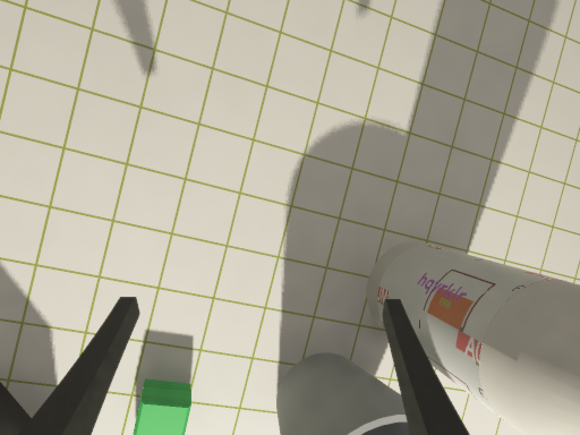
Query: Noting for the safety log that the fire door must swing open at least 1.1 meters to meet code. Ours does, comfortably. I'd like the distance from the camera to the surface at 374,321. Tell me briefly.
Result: That's 0.251 meters.
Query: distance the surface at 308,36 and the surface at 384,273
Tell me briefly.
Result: Just about 0.135 meters.
